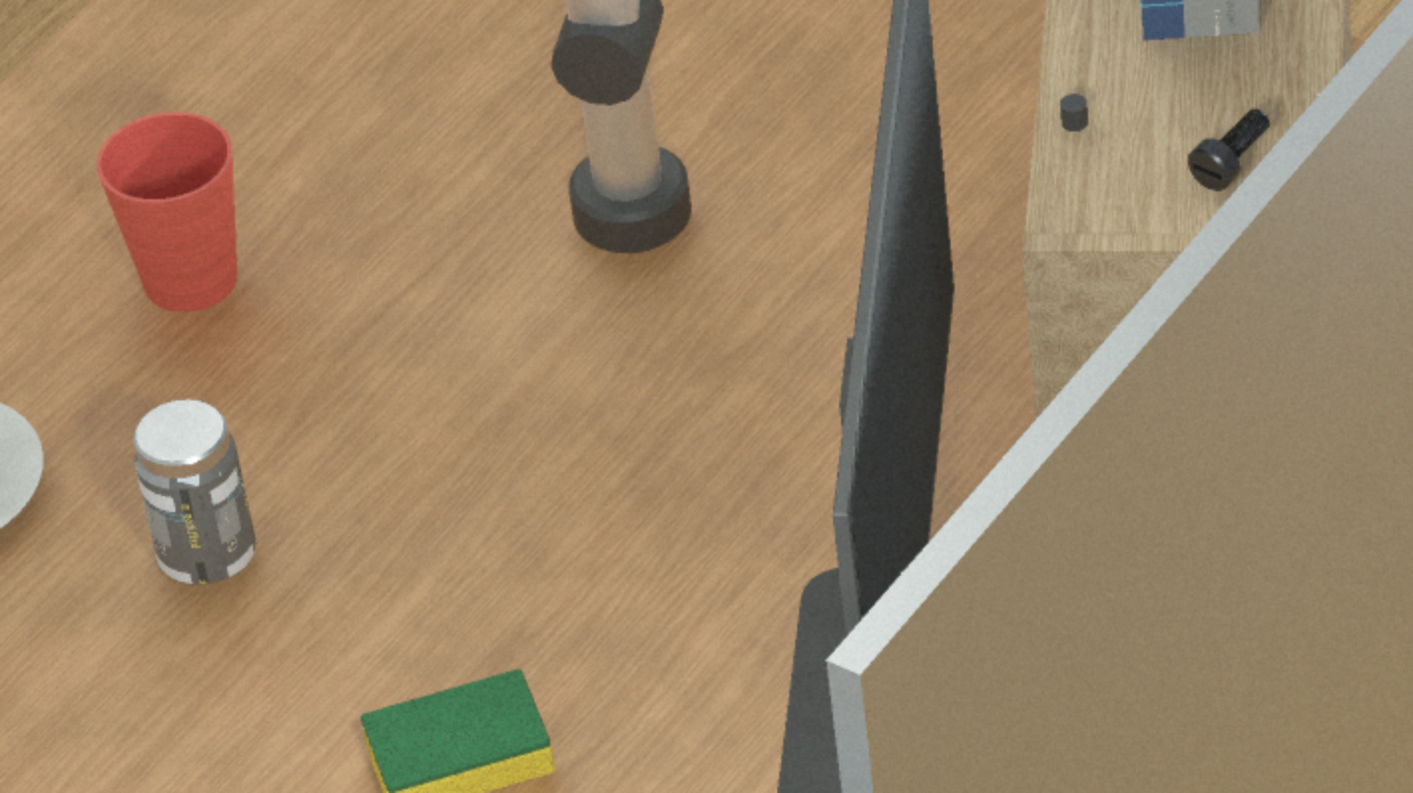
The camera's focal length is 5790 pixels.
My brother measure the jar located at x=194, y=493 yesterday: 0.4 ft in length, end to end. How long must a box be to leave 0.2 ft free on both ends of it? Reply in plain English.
That would be 0.8 ft.

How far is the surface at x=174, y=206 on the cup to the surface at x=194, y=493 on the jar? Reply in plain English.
I get 0.8 ft.

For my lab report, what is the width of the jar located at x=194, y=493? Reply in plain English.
0.2 ft wide.

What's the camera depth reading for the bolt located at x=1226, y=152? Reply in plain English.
It's 11.8 ft away.

